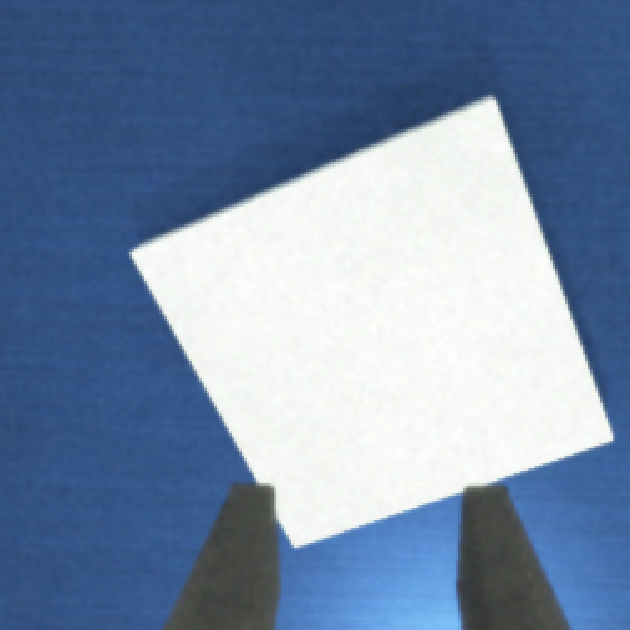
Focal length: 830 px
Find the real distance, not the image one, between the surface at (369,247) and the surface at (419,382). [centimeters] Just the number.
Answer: 3.2
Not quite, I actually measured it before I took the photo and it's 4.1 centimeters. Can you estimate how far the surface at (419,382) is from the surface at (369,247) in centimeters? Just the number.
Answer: 4.1
